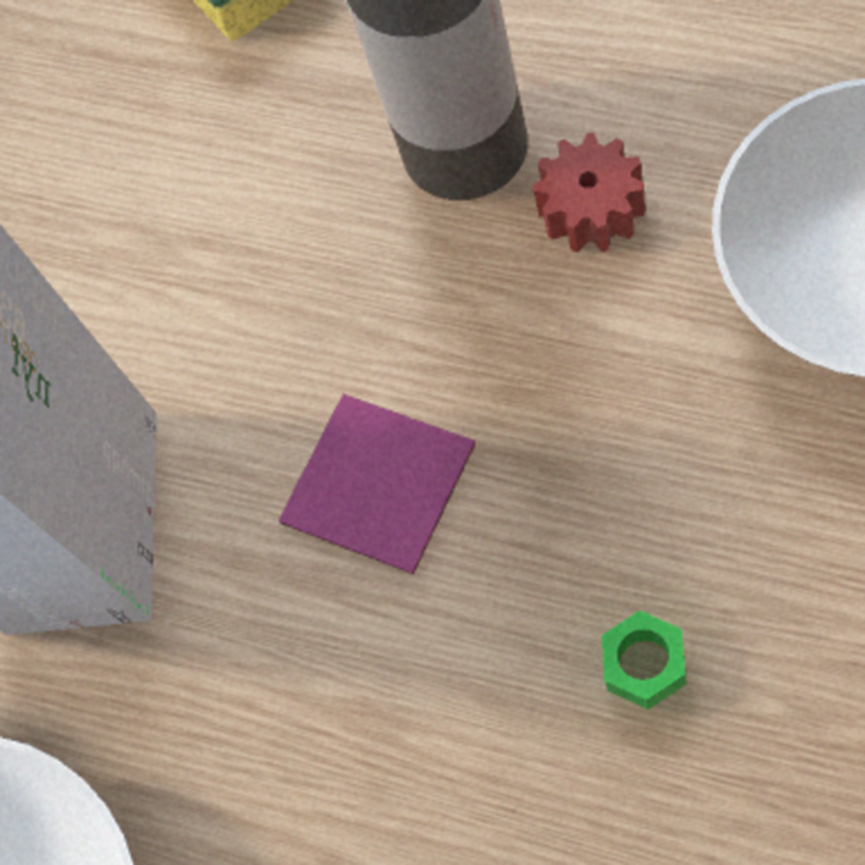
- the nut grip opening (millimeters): 31
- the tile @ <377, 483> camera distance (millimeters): 651
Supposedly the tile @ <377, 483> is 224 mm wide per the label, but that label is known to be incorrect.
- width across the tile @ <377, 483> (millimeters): 64
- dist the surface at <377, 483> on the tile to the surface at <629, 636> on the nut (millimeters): 131
